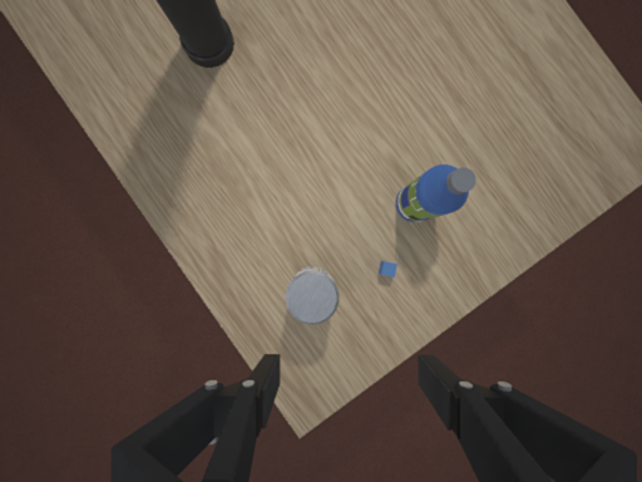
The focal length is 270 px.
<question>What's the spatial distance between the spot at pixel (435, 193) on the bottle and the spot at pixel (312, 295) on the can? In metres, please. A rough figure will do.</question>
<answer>They're about 0.21 m apart.</answer>
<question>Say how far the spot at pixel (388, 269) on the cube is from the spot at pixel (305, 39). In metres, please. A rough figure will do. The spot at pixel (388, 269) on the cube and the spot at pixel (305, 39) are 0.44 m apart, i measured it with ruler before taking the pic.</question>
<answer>I get 0.44 m.</answer>
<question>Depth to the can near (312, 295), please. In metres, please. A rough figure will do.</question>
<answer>The depth is 0.37 m.</answer>
